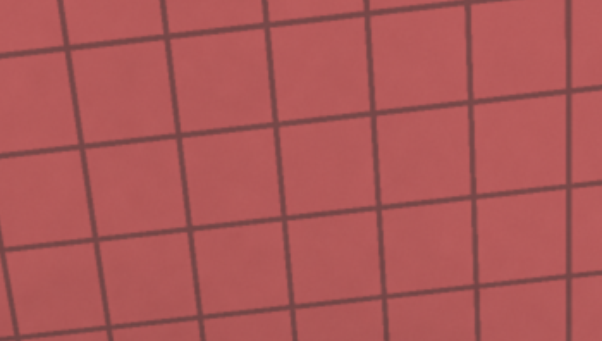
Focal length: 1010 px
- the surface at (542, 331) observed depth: 0.183 metres
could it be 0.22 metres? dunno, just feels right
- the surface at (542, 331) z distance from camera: 0.183 metres
